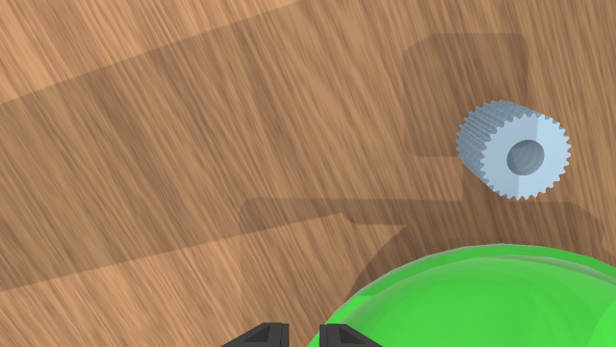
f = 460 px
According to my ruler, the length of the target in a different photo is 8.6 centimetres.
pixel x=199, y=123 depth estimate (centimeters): 15.7
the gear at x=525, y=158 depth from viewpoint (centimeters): 14.7
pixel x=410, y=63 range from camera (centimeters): 15.1
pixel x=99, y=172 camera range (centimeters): 16.3
